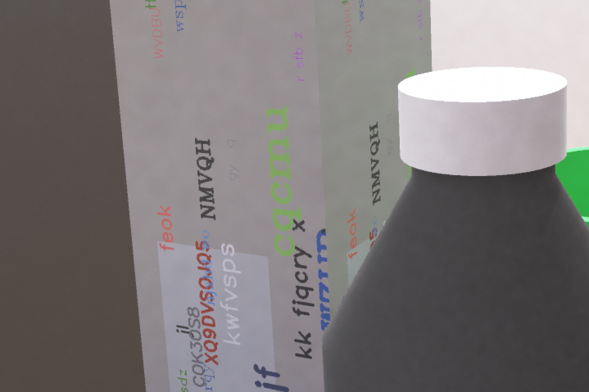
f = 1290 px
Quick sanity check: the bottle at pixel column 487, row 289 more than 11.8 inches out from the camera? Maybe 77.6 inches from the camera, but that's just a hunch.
no
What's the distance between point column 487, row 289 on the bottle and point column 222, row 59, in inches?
5.5
